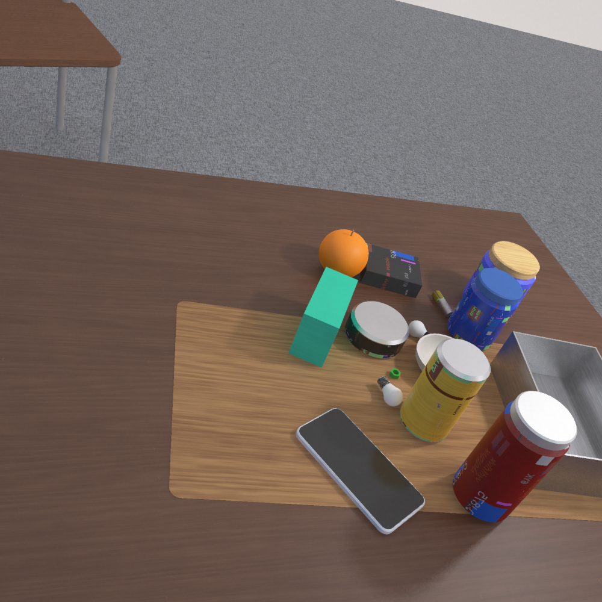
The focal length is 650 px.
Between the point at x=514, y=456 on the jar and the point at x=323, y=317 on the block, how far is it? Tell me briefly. About 0.273 meters apart.
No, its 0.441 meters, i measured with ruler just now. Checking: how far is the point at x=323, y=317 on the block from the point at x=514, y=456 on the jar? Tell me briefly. 0.441 meters
